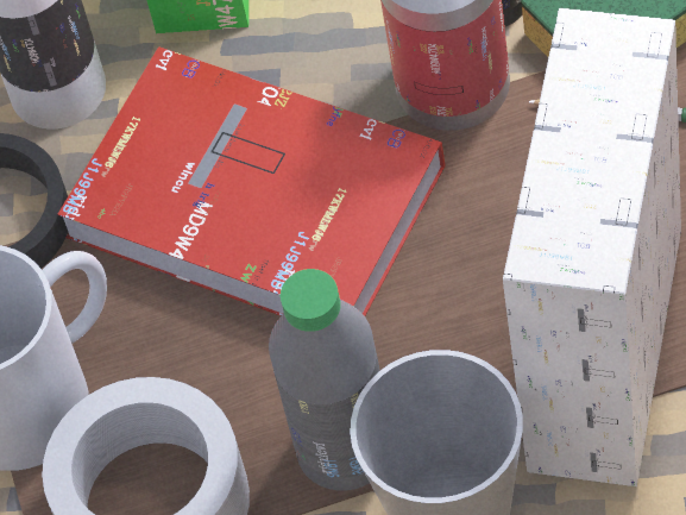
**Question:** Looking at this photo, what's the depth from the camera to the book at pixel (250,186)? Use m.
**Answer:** 1.74

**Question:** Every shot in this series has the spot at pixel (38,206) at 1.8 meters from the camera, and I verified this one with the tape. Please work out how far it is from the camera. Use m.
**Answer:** 1.8

